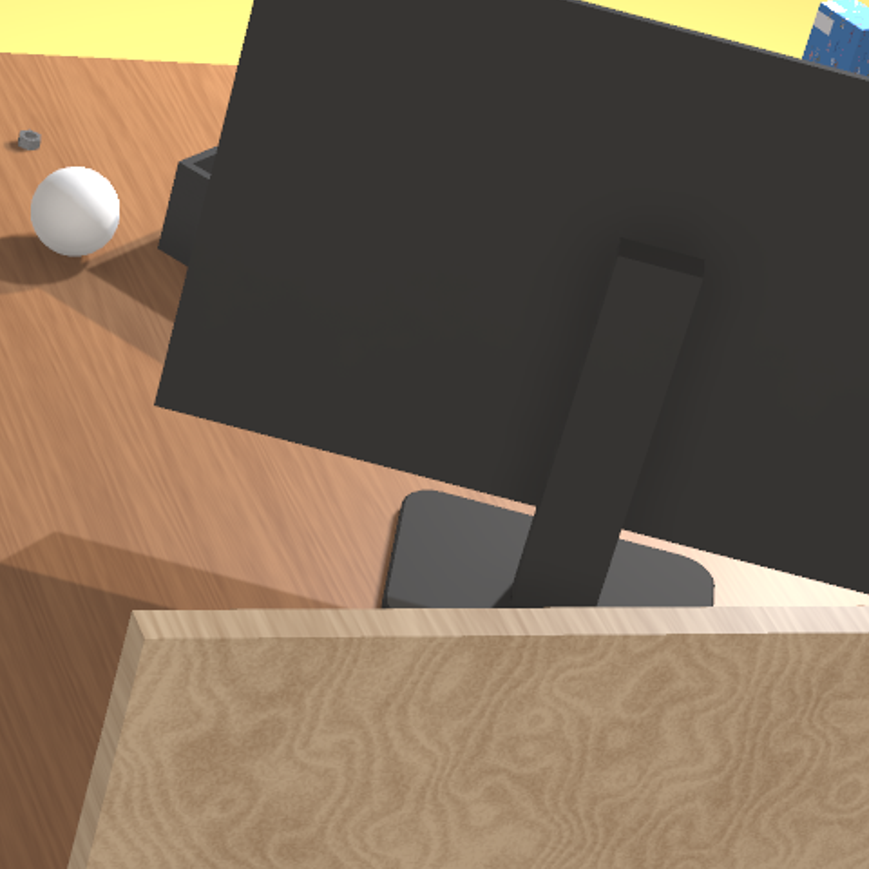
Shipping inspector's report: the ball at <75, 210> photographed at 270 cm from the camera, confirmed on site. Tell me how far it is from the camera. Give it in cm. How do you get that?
Distance ≈ 270.0 cm (from the question)
No estimate is needed, so the answer is 270.0 cm.
